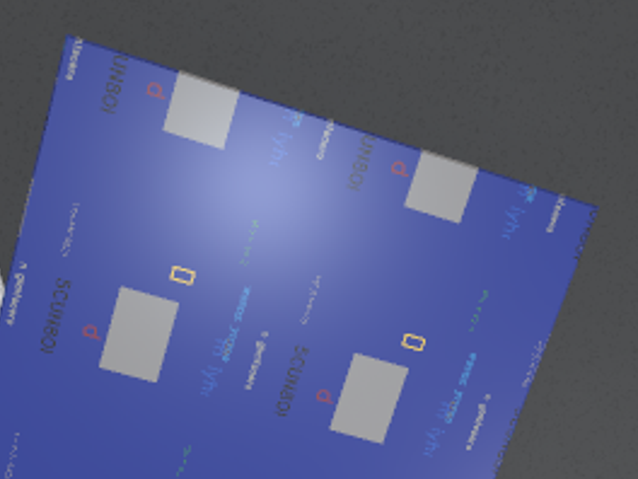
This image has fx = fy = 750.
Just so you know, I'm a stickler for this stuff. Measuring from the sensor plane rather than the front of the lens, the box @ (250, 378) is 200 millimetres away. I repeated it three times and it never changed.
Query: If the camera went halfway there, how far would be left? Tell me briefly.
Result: That comes to 100 millimetres.
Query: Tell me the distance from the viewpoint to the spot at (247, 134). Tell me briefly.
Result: That's 191 millimetres.
